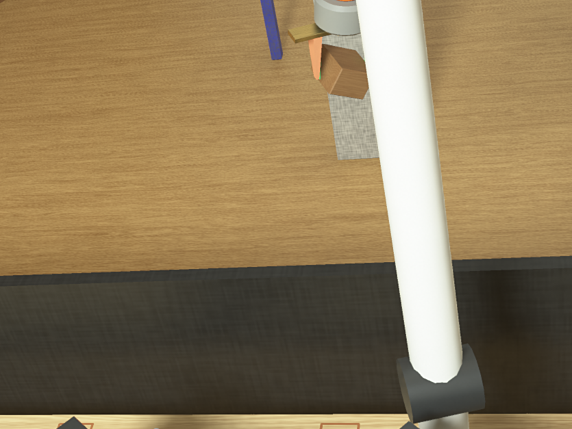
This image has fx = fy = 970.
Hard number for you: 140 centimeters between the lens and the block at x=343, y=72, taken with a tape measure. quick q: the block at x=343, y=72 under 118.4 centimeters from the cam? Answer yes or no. no
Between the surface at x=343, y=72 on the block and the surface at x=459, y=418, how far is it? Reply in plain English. Straight line: 53.3 centimeters.
